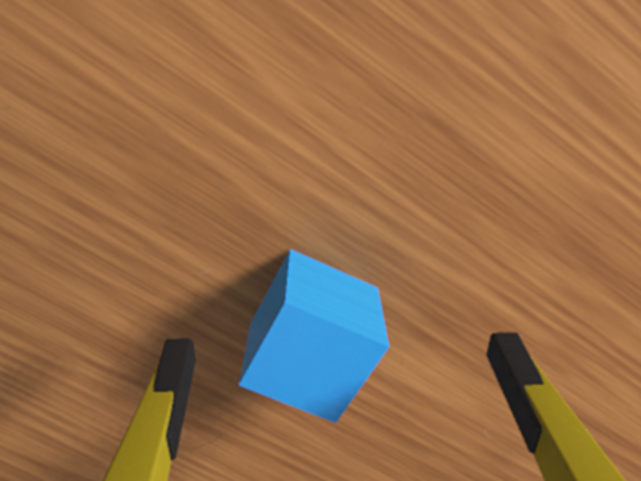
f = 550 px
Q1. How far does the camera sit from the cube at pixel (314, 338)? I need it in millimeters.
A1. 125 millimetres

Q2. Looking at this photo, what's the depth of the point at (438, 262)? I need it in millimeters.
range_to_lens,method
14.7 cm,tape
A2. 147 millimetres

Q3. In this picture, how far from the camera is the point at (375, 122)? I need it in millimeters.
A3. 130 millimetres

